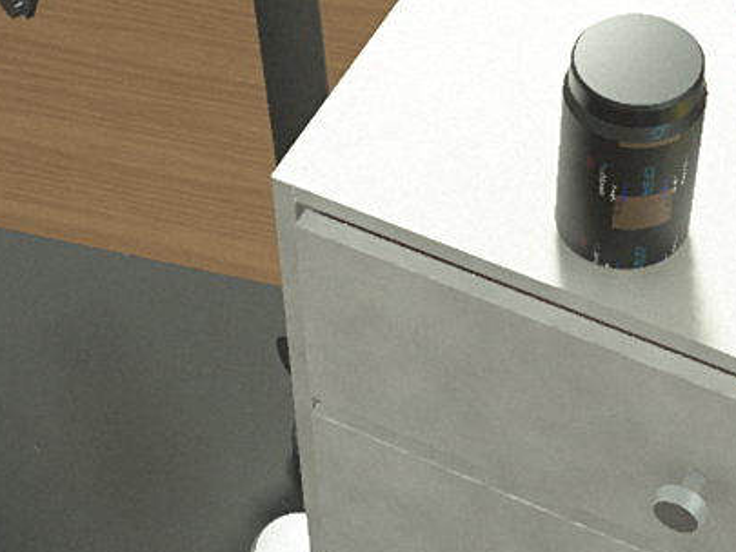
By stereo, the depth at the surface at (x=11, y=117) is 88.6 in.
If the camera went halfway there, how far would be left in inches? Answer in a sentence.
That would be 44.3 in.
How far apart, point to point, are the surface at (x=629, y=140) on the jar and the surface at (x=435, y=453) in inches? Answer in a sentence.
A straight line from the surface at (x=629, y=140) on the jar to the surface at (x=435, y=453) would be 8.4 in long.
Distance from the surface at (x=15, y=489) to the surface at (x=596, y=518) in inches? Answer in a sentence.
The 3D distance between the surface at (x=596, y=518) and the surface at (x=15, y=489) comes to 21.5 in.
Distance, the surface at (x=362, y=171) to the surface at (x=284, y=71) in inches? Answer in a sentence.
In the real scene, the surface at (x=362, y=171) and the surface at (x=284, y=71) are separated by 10.1 in, point to point.
